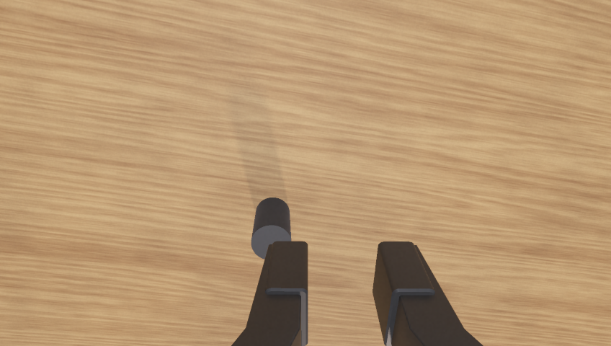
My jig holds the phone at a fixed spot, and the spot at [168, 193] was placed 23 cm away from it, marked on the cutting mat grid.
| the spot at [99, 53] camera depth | 20 cm |
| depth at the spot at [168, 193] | 23 cm |
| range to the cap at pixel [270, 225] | 20 cm |
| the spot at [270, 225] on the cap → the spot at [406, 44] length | 14 cm |
